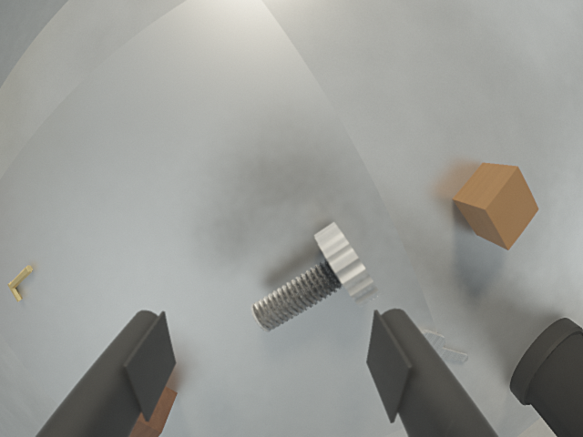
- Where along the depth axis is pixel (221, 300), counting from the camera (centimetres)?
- 14.8 centimeters
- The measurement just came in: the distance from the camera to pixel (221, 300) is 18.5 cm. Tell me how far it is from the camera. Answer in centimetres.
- 18.5 centimeters
